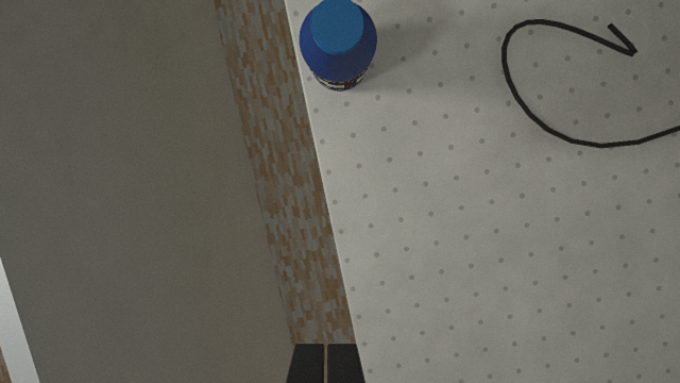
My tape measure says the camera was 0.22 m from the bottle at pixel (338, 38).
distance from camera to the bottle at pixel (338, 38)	0.22 m.
